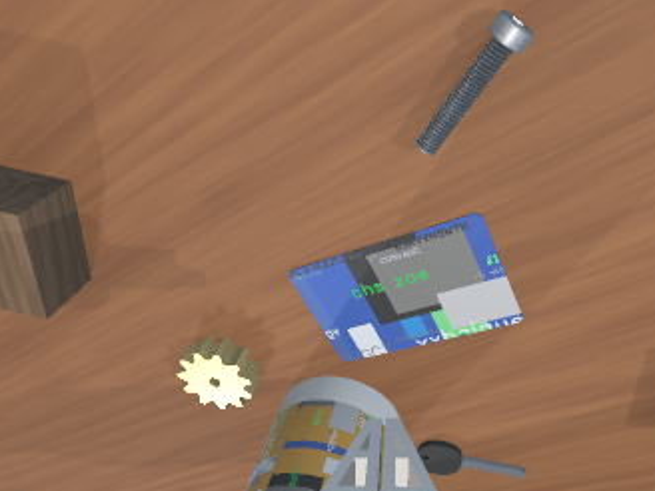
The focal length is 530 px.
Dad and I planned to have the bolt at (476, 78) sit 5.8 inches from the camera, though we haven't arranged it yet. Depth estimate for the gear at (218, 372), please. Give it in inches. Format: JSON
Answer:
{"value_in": 10.1}
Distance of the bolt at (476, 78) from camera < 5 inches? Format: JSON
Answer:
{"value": false}
